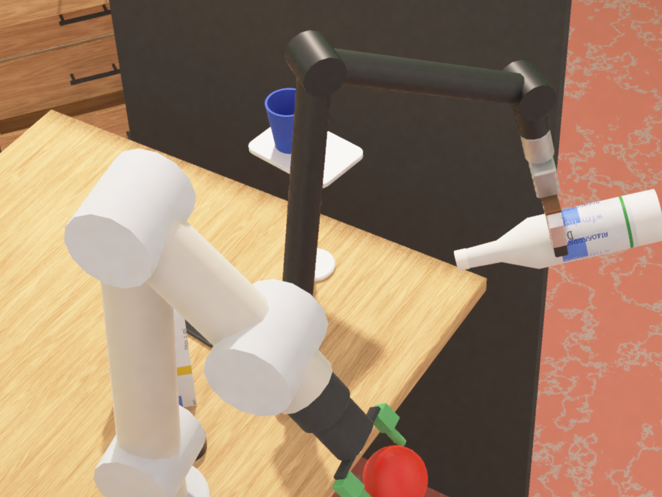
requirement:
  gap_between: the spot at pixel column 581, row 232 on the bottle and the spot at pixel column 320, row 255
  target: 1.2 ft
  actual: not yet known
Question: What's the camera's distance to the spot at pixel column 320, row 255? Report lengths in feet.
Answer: About 8 ft from the camera.

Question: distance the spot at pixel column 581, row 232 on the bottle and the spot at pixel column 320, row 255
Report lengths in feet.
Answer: Approximately 1.5 ft.

